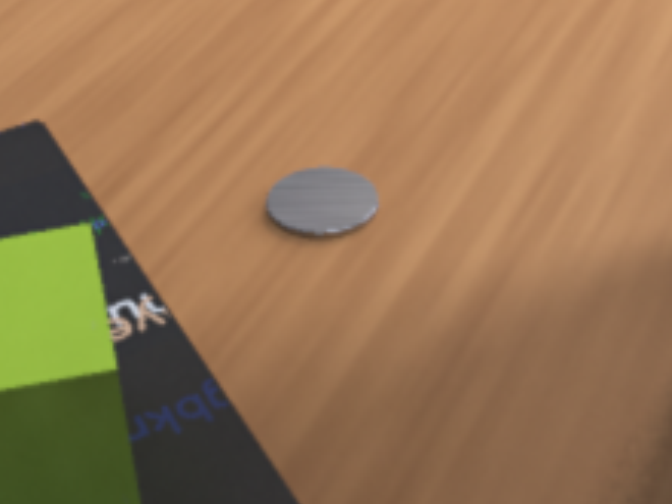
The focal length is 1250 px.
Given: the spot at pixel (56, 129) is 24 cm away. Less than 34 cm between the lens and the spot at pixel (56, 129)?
Yes
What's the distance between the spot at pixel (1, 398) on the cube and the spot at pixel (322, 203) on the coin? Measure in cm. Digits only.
9
